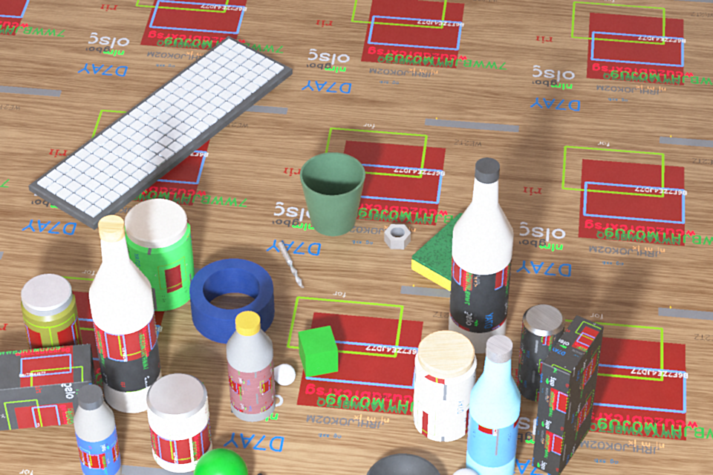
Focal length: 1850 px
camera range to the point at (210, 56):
2.8 meters
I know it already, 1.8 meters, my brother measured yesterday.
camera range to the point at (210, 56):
1.8 meters
